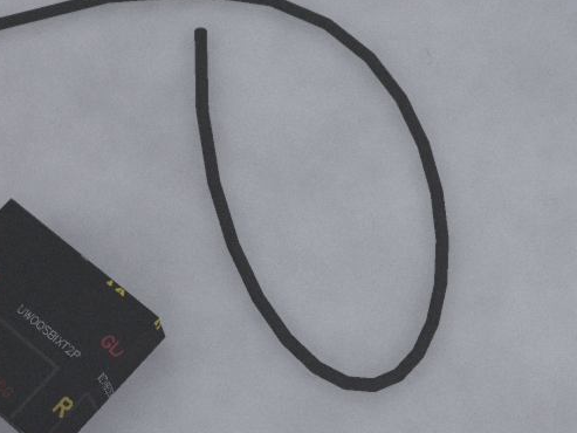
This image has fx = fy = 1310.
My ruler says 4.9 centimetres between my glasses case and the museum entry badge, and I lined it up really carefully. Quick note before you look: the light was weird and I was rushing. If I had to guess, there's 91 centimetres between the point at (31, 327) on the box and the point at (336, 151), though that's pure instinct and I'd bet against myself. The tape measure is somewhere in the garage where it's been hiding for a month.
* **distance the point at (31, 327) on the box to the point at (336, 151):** 17.4 centimetres
